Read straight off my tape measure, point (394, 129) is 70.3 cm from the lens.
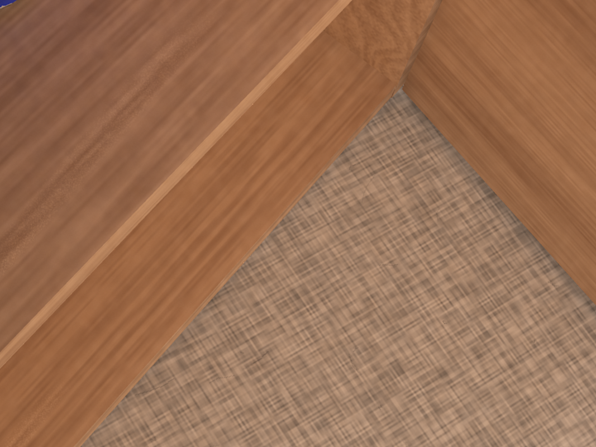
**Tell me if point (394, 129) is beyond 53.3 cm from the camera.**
yes

